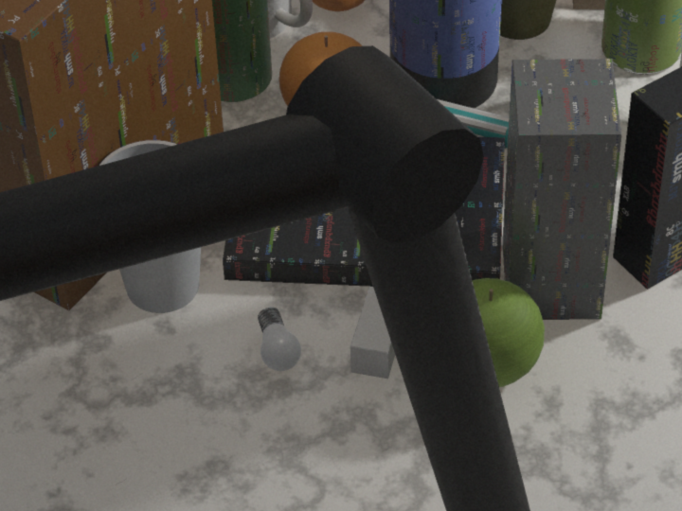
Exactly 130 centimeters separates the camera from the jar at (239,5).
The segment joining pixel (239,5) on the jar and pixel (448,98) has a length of 15 centimeters.
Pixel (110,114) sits 119 centimeters from the camera.
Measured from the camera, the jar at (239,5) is 130 centimeters away.
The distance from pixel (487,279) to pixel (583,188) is 8 centimeters.
